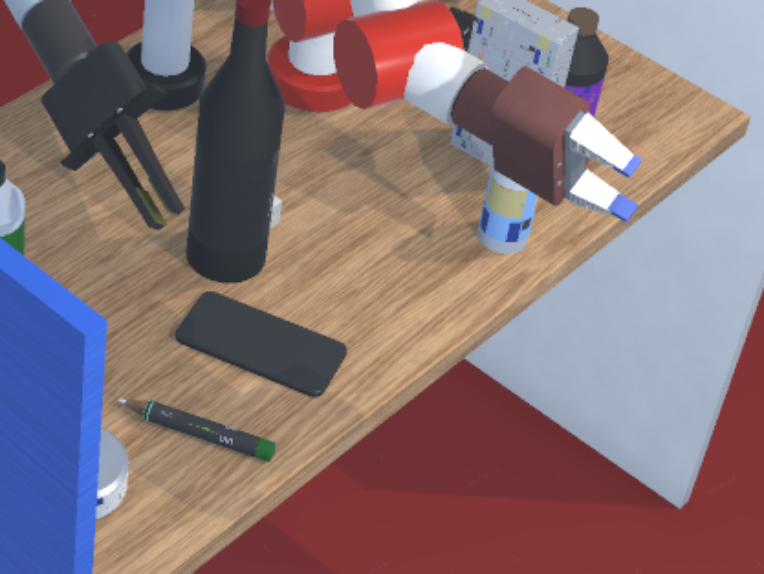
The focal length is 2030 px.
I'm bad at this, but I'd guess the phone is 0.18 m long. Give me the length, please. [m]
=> 0.15 m.
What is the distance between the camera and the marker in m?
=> 1.73 m.
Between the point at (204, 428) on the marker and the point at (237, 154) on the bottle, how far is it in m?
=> 0.24 m.
